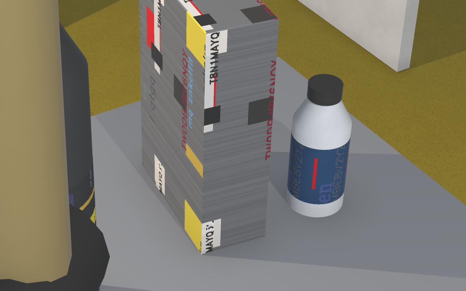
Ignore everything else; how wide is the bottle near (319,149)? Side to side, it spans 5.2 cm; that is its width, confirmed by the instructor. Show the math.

Actual size ≈ 5.2 cm (from the question)
Answer: 5.2 cm
